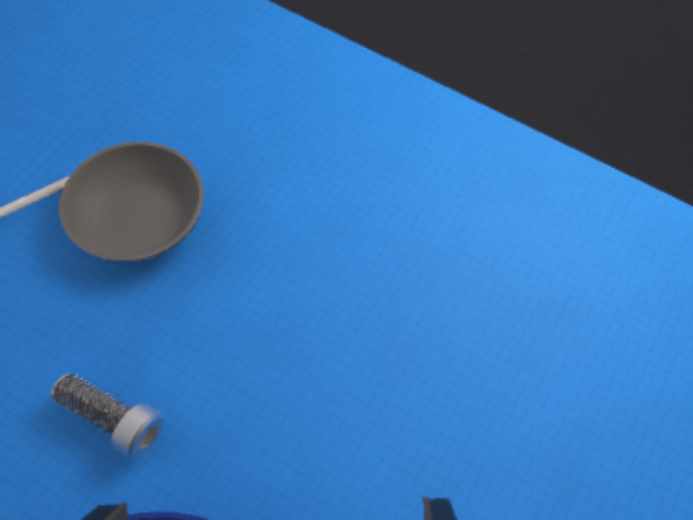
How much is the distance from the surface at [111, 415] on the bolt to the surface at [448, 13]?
About 141.3 cm.
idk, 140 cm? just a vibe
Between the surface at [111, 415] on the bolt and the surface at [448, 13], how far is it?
About 141.3 cm.
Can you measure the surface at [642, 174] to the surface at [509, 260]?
About 104.3 cm.
